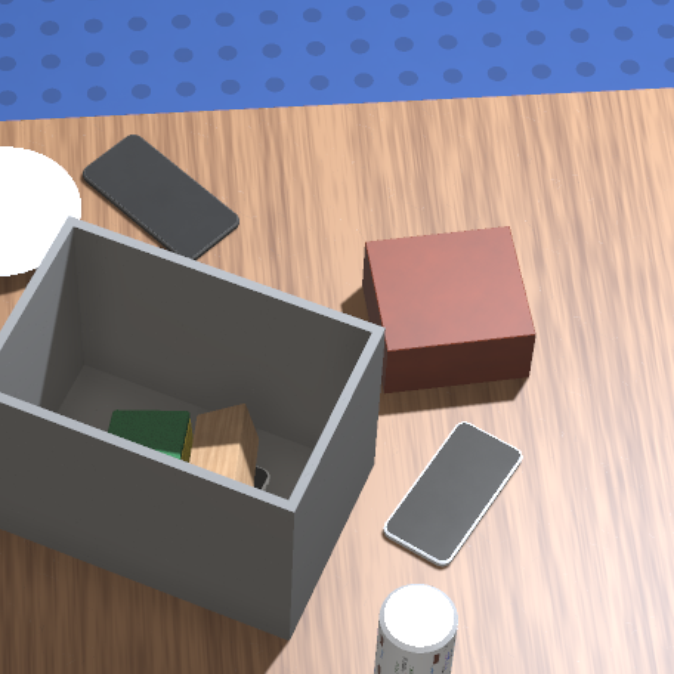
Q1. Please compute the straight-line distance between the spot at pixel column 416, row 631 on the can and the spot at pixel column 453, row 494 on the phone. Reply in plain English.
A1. approx 0.24 m

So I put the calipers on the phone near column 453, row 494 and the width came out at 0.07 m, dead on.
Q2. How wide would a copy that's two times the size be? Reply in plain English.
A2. It works out to 0.14 m.

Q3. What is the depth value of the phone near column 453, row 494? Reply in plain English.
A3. That's 2.52 m.

